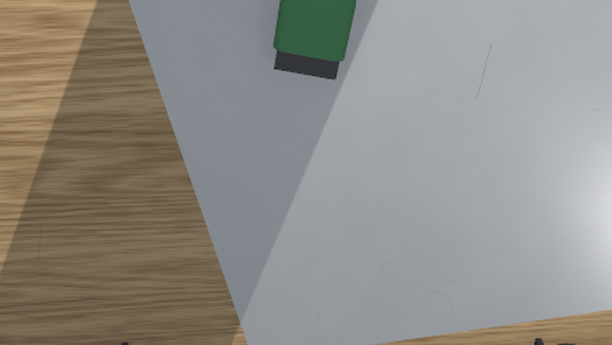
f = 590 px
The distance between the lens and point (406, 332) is 40.2 centimeters.
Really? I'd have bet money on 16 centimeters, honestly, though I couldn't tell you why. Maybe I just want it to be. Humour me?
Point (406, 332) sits 40.2 centimeters from the camera.
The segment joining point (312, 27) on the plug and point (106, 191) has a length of 15.7 centimeters.
